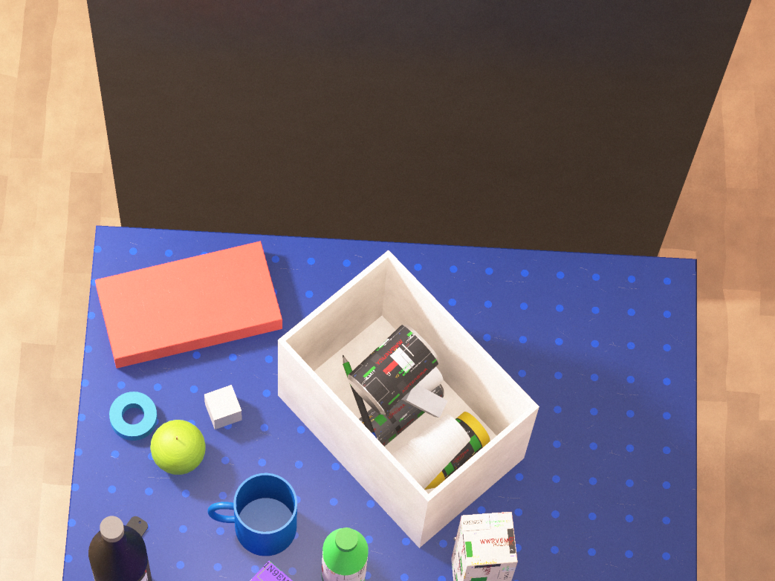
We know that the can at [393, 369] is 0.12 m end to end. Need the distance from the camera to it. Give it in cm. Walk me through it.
True size = 12.0 cm (from the question)
Edge pixels: (362, 398), (424, 340)
Size in the image = √((424 − 362)² + (398 − 340)²) = 85 px
Focal length ≈ 2450 px
Depth = focal length × true size / size in the image = 2450 × 12.0 / 85 = 345.9 cm
